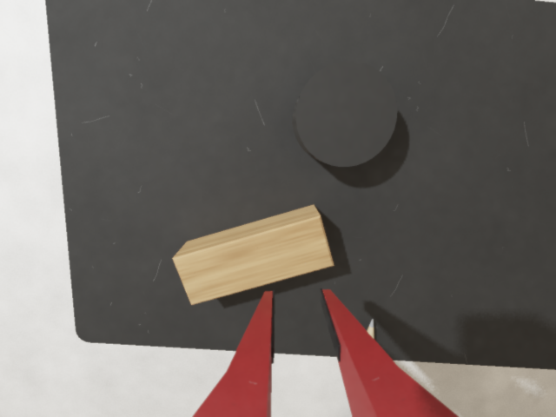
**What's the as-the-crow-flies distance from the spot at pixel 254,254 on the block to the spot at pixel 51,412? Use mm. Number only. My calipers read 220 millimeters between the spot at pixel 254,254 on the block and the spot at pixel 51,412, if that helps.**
220

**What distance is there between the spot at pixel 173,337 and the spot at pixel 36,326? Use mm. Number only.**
99

